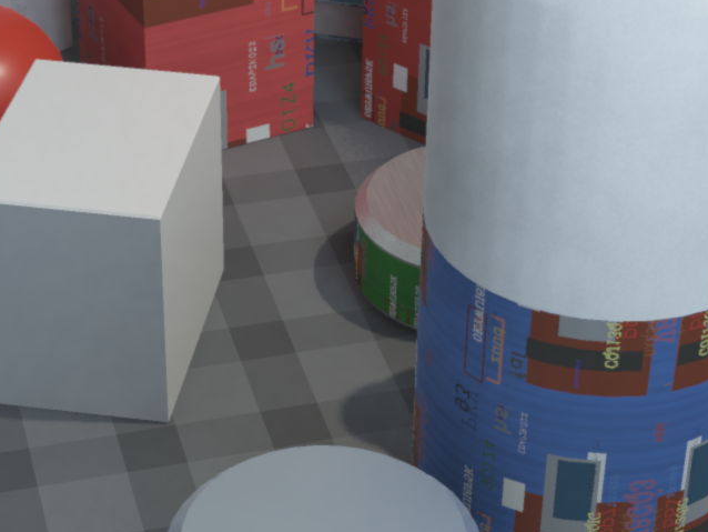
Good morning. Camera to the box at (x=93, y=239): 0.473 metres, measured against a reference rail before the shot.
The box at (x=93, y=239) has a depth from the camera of 0.473 metres.
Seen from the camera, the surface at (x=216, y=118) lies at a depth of 0.523 metres.
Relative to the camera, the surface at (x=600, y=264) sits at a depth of 0.34 metres.
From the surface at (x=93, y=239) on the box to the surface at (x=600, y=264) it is 0.166 metres.
